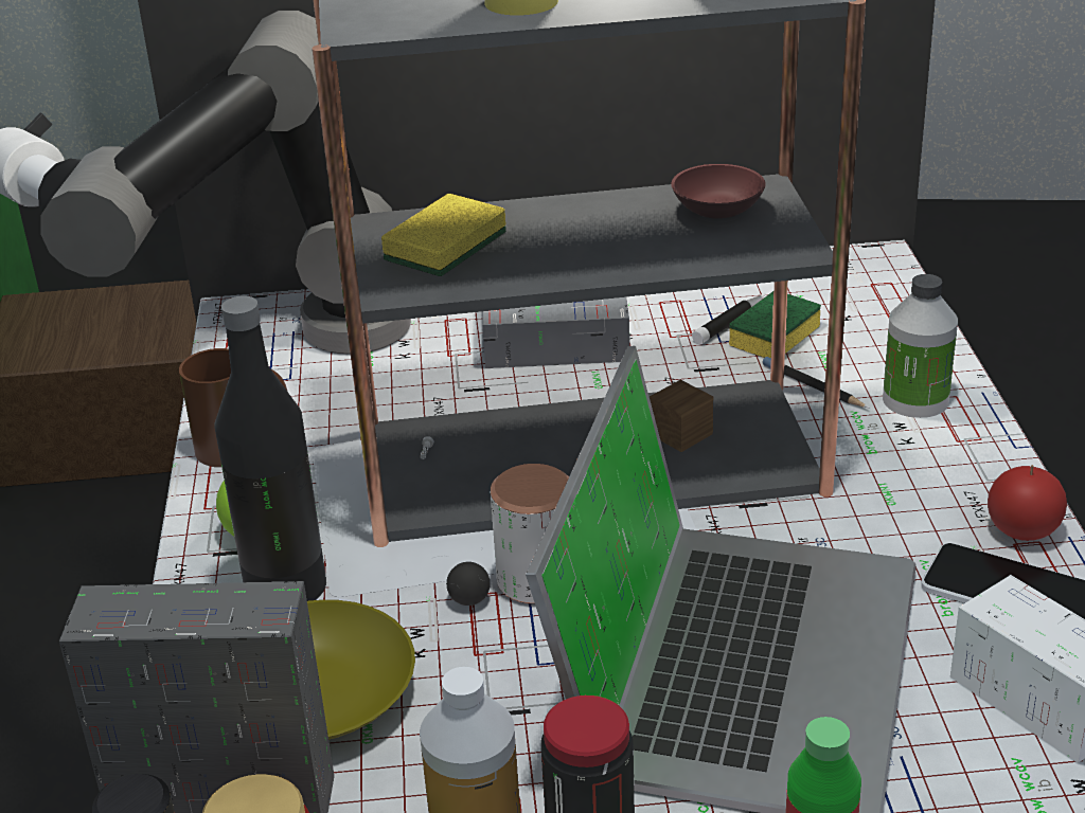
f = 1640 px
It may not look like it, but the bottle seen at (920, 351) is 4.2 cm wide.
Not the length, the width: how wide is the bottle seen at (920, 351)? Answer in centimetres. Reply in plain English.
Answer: That's given as 4.2 cm.
